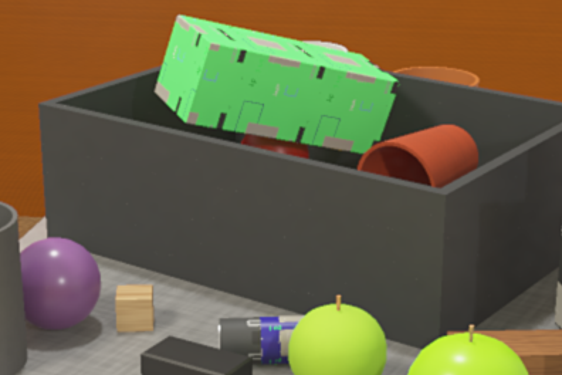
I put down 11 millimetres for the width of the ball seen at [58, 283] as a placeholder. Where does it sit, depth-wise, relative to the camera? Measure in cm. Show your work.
Physical span ≈ 5.4 cm
Opposite edges: (24, 285), (100, 280)
Apparent span = √((100 - 24)² + (285 - 280)²) = 76 px
Focal length ≈ 1410 px
Distance = focal length · physical span / apparent span = 1410 · 5.4 / 76 = 100.2 cm
